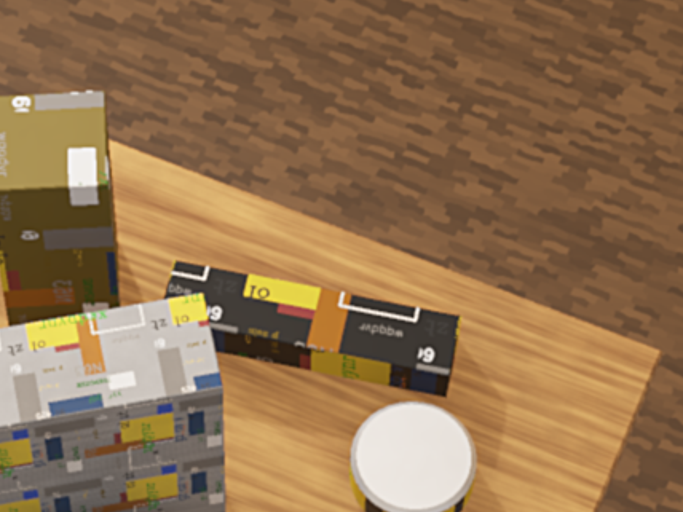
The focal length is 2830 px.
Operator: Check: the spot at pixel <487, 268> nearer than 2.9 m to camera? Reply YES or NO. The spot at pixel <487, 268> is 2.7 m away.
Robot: YES
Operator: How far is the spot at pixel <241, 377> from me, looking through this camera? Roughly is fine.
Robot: Depth: 1.7 m.
